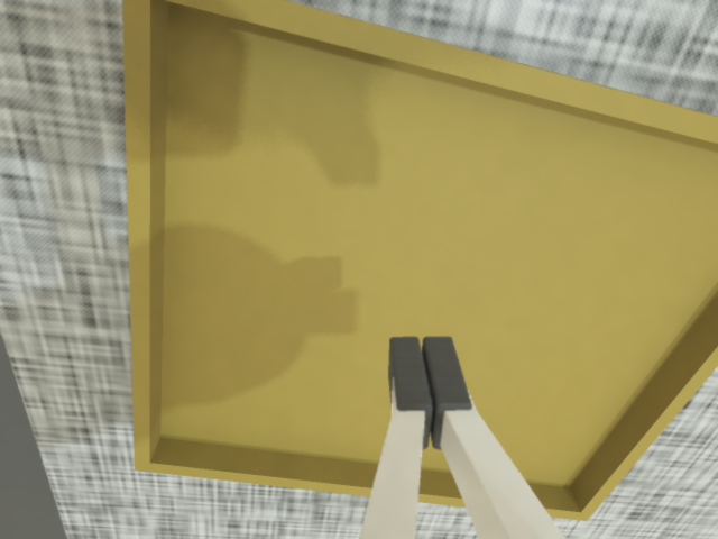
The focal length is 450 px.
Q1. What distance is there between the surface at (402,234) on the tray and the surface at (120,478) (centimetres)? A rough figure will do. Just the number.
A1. 20

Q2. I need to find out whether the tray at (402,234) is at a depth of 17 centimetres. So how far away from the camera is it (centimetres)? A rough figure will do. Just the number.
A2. 16

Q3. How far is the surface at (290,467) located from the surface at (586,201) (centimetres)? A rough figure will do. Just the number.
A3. 17

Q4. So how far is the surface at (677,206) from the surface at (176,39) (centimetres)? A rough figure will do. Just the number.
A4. 17

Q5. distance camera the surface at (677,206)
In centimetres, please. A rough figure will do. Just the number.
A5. 16

